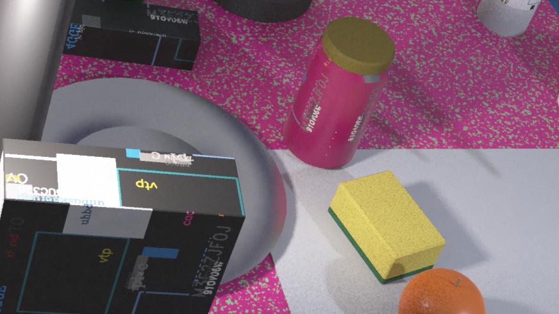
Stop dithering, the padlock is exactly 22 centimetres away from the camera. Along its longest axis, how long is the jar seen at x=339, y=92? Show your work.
Distance ≈ 133.2 cm
Edge pixels: (310, 164), (368, 20)
Span in pixels = √((368 − 310)² + (164 − 20)²) = 155 px
Focal length ≈ 1420 px
Physical span = distance × span in pixels / focal length = 133.2 × 155 / 1420 = 14.5 cm
